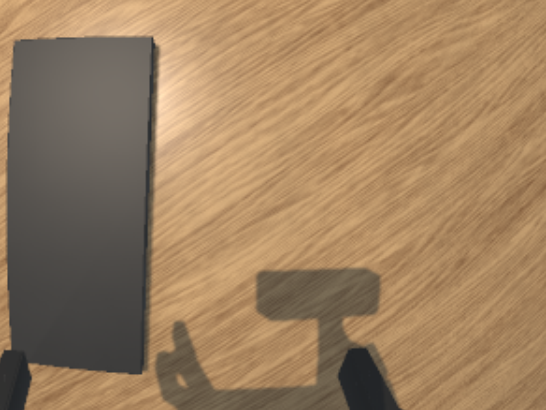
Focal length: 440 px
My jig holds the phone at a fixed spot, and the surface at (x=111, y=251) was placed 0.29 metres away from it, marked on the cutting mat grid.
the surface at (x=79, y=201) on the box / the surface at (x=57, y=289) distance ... 0.07 metres.
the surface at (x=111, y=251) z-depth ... 0.29 metres.
